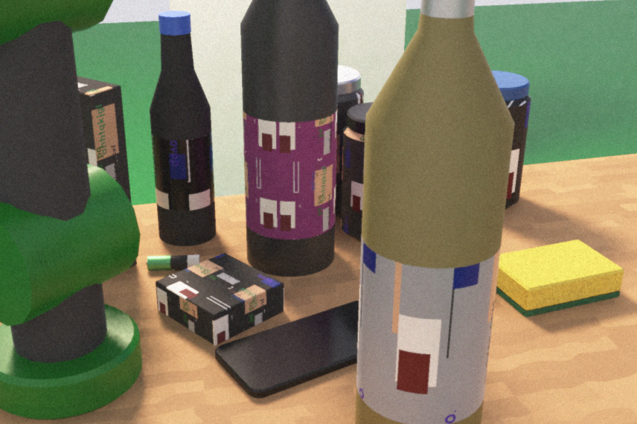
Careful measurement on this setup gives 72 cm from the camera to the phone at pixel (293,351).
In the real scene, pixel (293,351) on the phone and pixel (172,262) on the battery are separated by 20.4 cm, point to point.
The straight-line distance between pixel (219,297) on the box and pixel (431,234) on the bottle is 29.5 cm.
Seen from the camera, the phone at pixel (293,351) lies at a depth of 72 cm.
